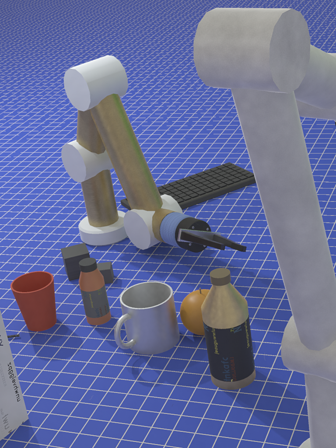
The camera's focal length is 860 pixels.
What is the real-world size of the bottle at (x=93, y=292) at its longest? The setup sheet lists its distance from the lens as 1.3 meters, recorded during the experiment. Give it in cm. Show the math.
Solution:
Distance ≈ 130.0 cm (your figure)
Endpoints: (86, 258), (100, 324)
Span in pixels = sqrt((100 - 86)^2 + (324 - 258)^2) = 67 px
True span = distance * span in pixels / focal length = 130.0 * 67 / 860 = 10.1 cm
